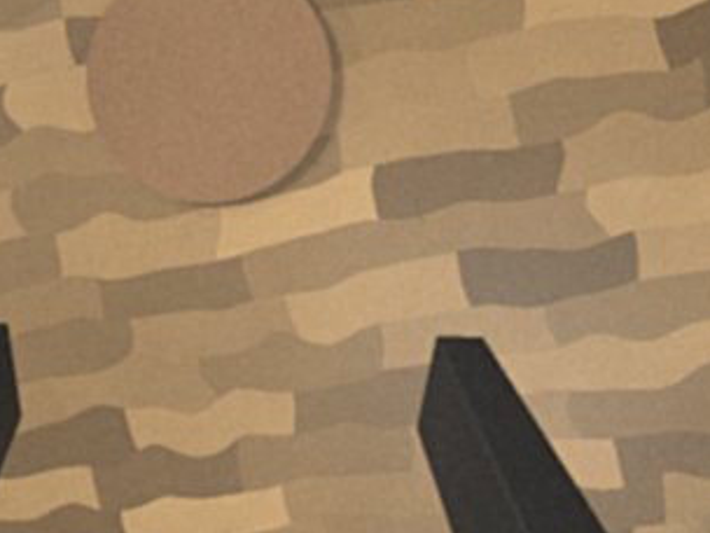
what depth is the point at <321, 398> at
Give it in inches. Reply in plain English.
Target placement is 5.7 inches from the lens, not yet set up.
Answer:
Approximately 11 inches.
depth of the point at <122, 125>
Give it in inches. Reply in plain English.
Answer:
The depth is 9.8 inches.
